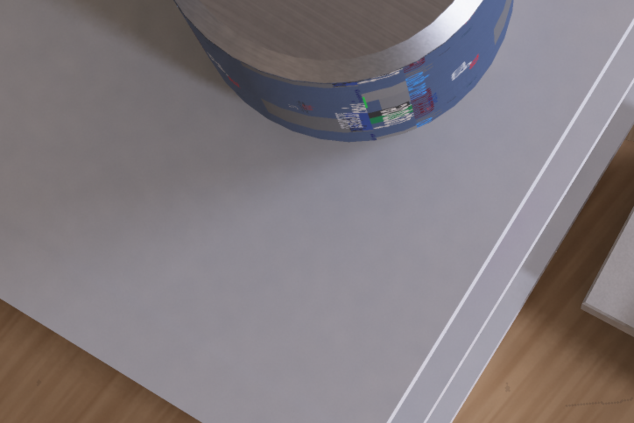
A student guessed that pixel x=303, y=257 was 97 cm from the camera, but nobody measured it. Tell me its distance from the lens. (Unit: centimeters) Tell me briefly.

Depth: 83.6 cm.

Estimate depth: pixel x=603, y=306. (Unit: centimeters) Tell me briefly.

Somewhere near 114.3 cm.

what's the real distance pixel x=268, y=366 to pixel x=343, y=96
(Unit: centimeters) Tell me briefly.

roughly 10 cm

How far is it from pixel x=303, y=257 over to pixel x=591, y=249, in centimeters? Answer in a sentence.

The distance is about 34.7 cm.

